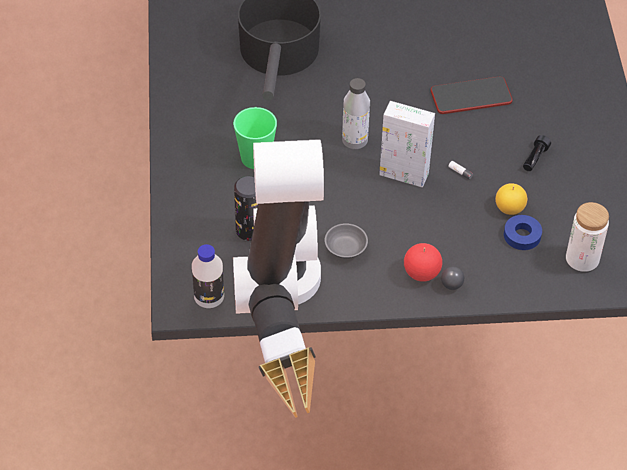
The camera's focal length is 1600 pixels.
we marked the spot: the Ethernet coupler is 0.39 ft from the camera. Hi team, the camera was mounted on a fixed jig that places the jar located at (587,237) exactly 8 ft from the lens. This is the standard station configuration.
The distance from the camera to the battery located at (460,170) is 9 ft.
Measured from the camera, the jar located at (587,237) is 8 ft away.
